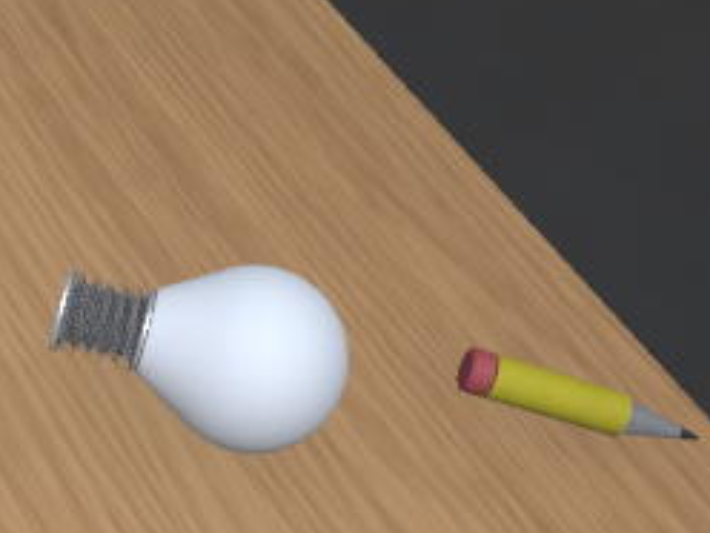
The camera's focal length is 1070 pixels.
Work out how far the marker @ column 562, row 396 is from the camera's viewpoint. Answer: 0.37 meters
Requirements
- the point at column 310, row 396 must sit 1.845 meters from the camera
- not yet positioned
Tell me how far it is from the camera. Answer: 0.298 meters
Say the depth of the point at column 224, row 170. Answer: 0.404 meters
